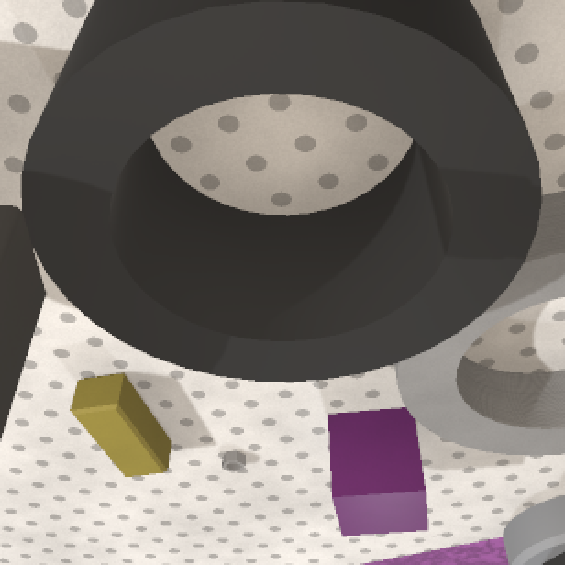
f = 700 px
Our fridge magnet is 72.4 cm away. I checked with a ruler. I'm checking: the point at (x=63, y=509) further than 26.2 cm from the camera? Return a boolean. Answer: true
